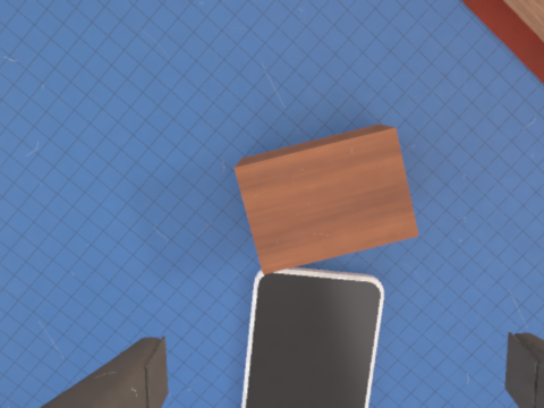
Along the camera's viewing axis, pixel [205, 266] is 0.305 m out.
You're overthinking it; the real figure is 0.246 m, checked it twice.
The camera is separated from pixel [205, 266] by 0.246 m.
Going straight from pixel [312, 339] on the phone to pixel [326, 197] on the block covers 0.075 m.
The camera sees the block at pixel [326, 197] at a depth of 0.202 m.
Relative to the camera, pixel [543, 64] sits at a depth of 0.786 m.
